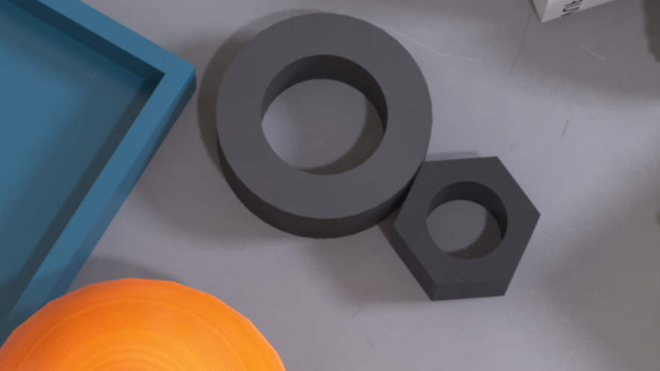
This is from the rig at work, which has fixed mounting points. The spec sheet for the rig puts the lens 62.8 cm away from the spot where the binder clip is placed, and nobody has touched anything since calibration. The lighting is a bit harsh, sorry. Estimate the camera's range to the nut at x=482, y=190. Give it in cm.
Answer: 63.9 cm
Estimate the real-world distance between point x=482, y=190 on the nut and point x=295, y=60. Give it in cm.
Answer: 5.7 cm
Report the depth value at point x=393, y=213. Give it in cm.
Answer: 64.9 cm
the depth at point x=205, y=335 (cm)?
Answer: 57.2 cm
